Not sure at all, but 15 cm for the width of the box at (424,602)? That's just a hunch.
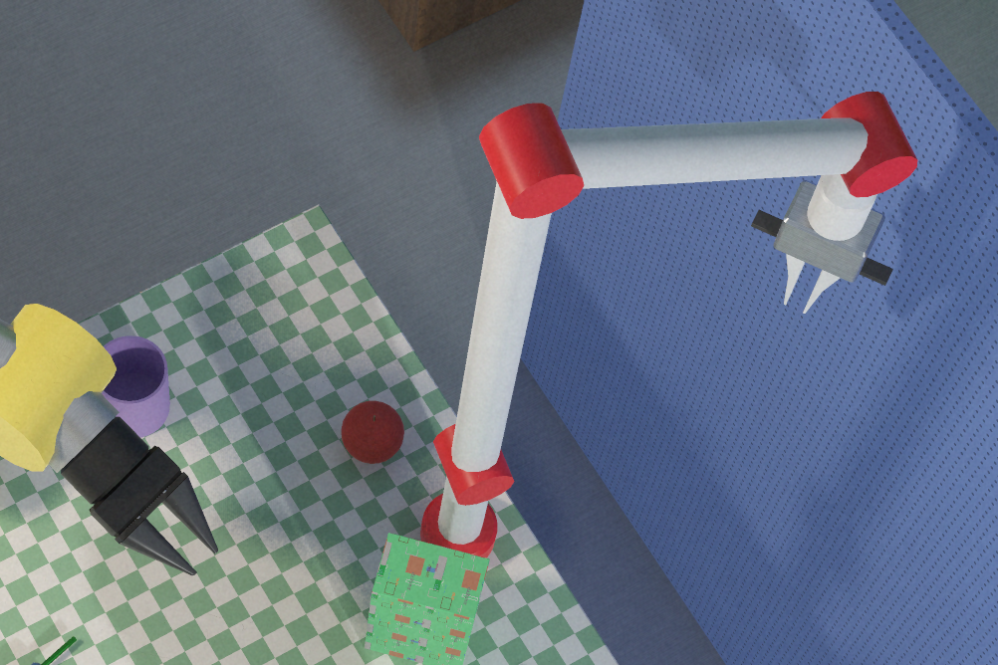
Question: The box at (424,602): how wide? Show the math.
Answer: Depth ≈ 229.2 cm
Edges: (372, 589), (474, 616)
Span in pixels = √((474 - 372)² + (616 - 589)²) = 106 px
Focal length ≈ 2410 px
Physical span = depth × span in pixels / focal length = 229.2 × 106 / 2410 = 10.1 cm
